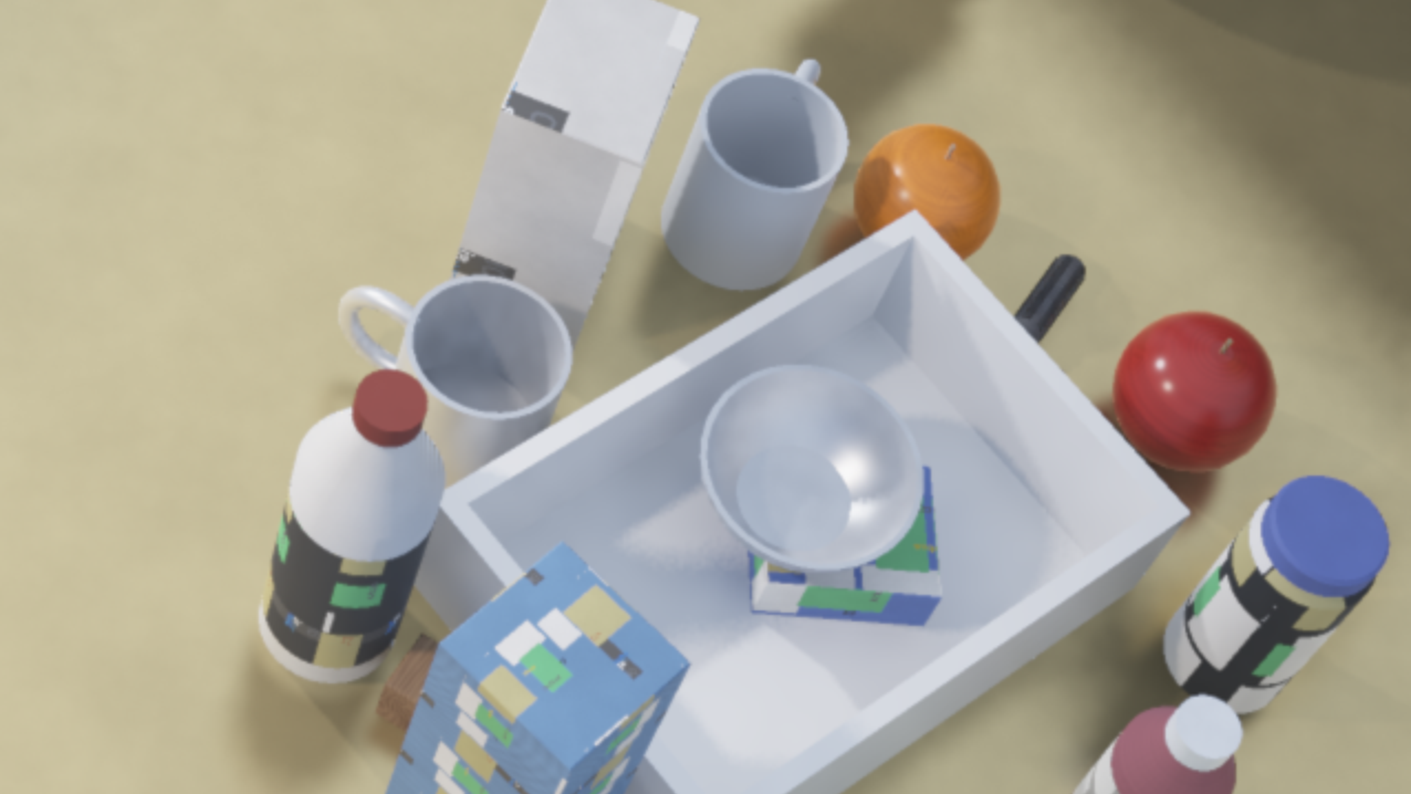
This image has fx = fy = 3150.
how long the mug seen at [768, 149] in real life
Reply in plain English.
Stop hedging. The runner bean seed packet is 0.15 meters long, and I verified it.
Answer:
around 0.11 meters
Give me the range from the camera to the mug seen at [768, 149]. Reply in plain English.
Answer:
That's 1.59 meters.
